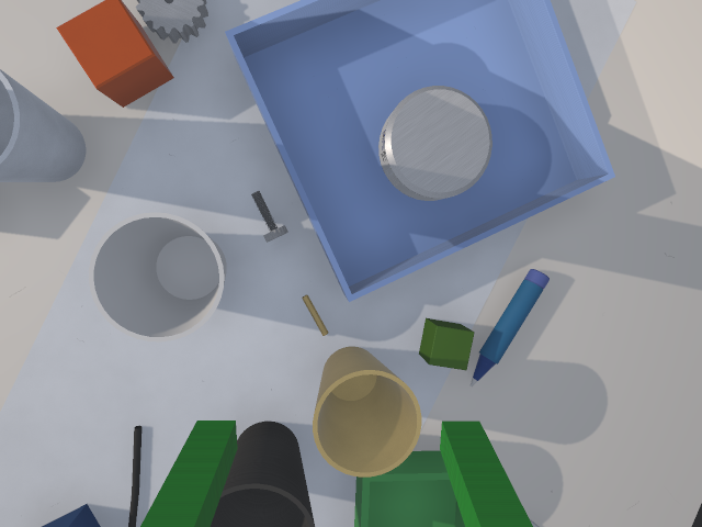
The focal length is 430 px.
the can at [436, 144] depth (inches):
13
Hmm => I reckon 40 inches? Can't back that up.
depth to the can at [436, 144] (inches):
13
